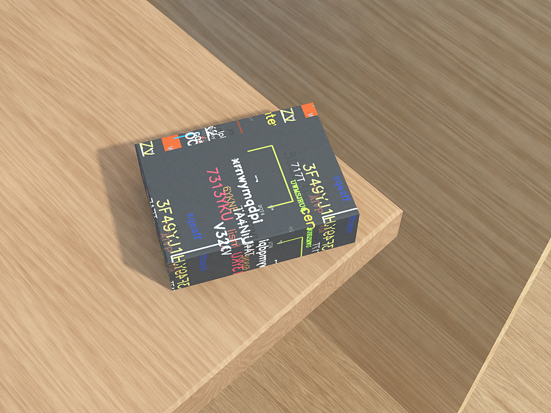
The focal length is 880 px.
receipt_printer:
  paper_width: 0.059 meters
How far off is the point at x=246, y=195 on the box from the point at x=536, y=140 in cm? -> From the point at x=246, y=195 on the box to the point at x=536, y=140 it is 39.9 centimetres.
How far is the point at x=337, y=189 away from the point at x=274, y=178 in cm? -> The distance from the point at x=337, y=189 to the point at x=274, y=178 is 3.1 centimetres.
